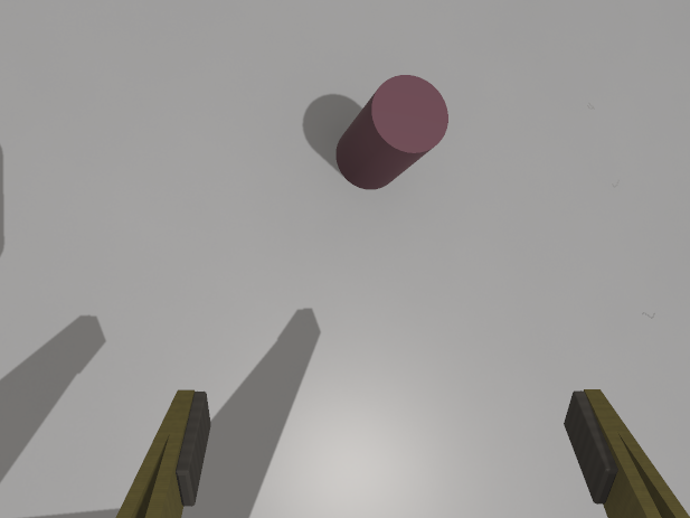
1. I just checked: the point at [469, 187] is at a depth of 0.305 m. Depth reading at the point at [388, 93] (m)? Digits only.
0.241
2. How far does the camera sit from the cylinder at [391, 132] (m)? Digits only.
0.239
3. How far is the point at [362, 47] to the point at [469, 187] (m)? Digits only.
0.081
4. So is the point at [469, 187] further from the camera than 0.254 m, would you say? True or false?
True.
